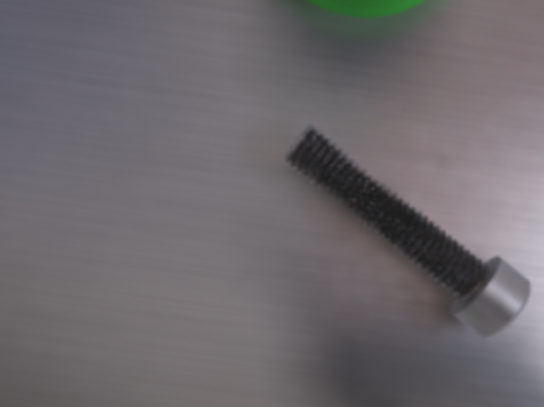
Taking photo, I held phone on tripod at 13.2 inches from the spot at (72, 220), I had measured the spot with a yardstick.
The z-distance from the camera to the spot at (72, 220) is 13.2 inches.
